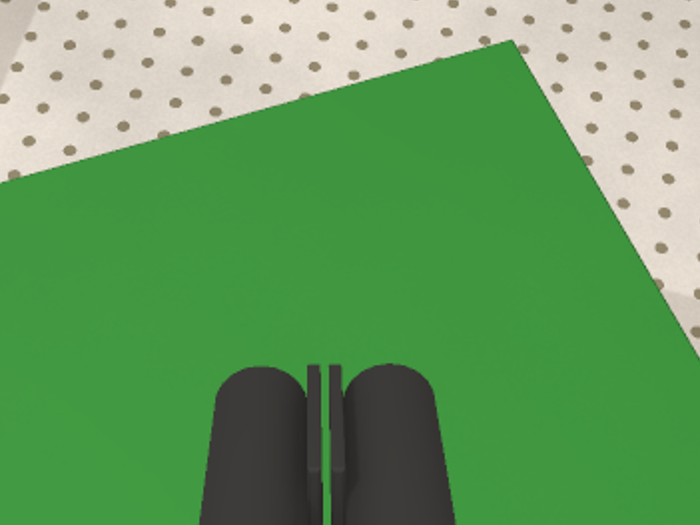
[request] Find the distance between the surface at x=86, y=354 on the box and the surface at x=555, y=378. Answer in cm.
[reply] 7.3 cm.
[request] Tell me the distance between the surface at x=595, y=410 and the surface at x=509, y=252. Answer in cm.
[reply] 3 cm.
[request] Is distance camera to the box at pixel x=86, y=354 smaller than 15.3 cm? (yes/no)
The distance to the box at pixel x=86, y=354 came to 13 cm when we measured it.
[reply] Yes.
